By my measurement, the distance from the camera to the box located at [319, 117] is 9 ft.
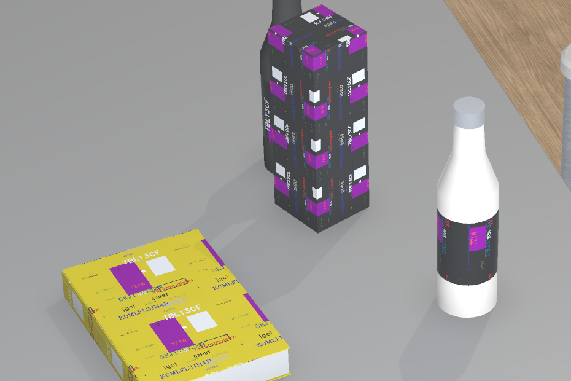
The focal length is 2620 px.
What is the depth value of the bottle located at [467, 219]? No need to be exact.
9 ft
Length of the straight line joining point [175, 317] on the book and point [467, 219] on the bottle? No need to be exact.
1 ft
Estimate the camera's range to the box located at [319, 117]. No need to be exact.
9 ft
